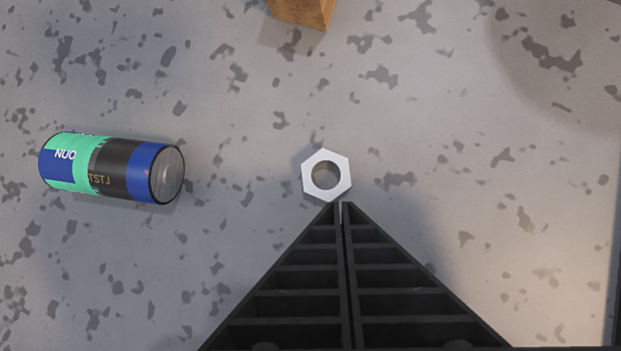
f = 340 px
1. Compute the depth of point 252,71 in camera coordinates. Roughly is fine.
15 centimeters
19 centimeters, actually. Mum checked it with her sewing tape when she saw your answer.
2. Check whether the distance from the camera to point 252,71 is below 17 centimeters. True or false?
False
